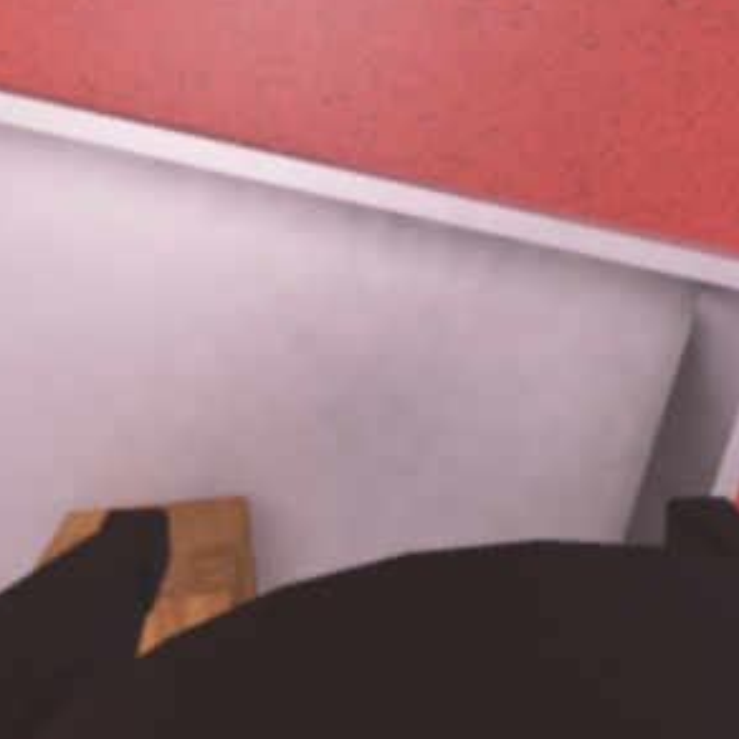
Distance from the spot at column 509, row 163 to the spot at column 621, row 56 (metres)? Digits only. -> 0.039
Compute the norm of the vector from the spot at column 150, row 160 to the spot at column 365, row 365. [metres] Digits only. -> 0.079
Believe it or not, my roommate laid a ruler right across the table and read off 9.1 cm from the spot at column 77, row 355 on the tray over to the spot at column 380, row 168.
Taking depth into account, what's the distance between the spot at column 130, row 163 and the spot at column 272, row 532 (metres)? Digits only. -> 0.104
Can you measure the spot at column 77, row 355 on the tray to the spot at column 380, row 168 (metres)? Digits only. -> 0.091
